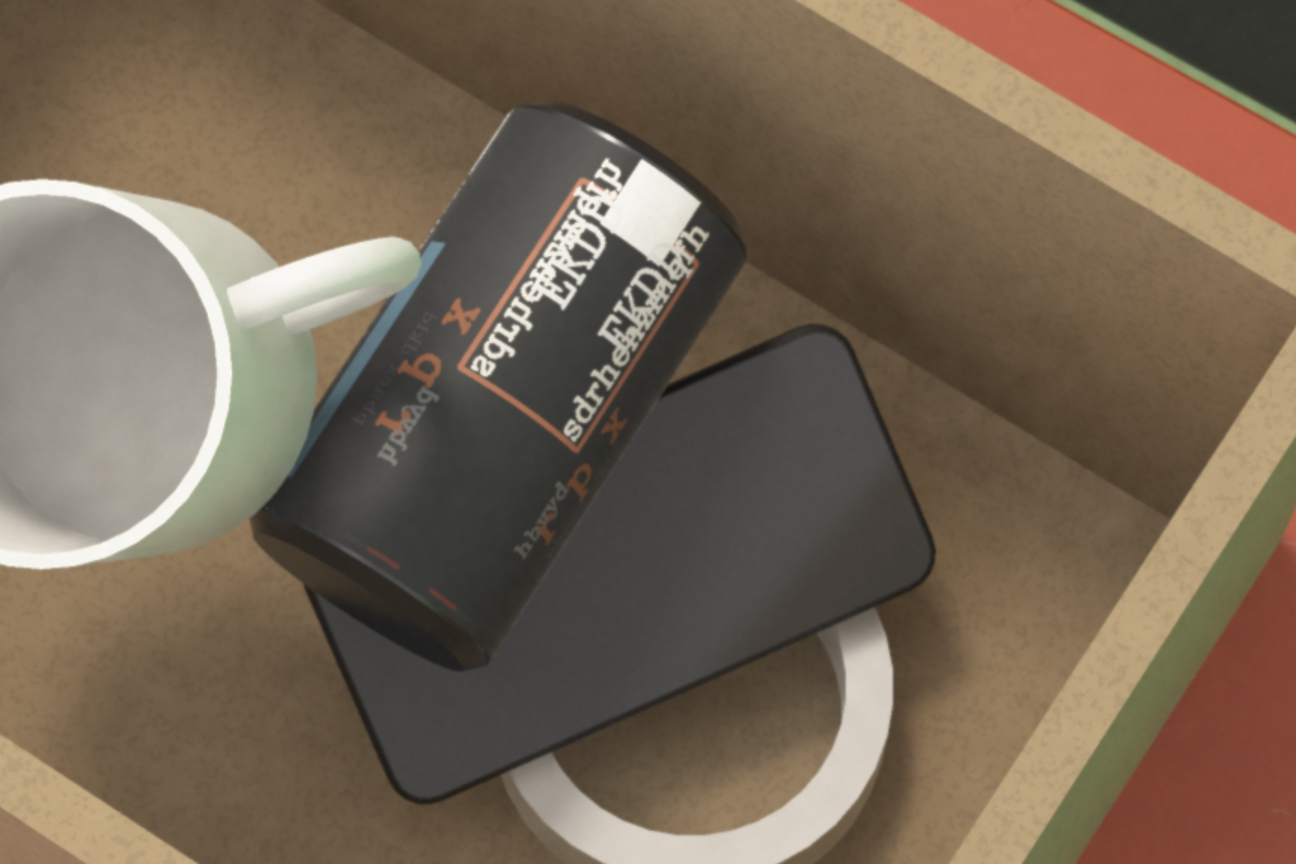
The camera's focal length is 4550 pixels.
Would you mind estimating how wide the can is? 6.5 centimeters.
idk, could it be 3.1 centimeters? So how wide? 6.5 centimeters.
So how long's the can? 13 centimeters.
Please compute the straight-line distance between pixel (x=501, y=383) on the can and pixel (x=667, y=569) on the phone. 8.7 centimeters.
